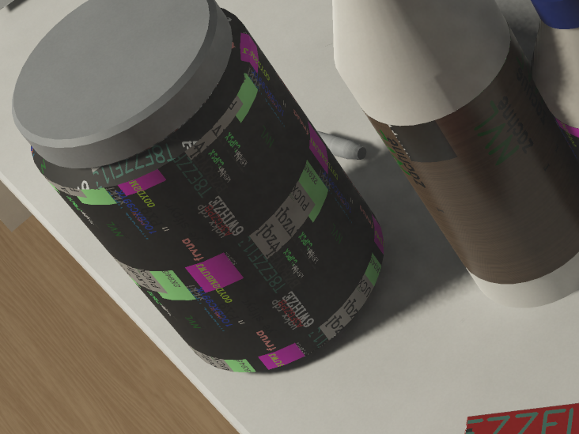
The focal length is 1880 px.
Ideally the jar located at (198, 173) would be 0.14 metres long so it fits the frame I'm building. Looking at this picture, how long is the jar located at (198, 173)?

0.15 metres

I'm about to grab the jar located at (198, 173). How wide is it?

0.09 metres

